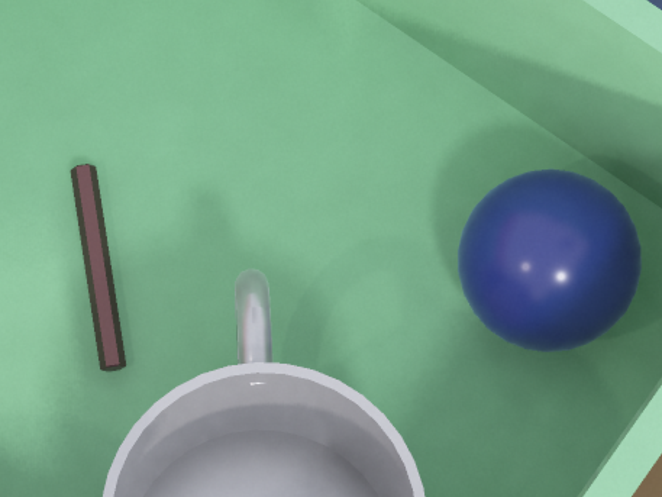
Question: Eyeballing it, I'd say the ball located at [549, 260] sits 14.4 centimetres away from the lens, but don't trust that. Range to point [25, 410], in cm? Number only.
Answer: 83.1

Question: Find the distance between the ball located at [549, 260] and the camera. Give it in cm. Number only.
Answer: 79.2

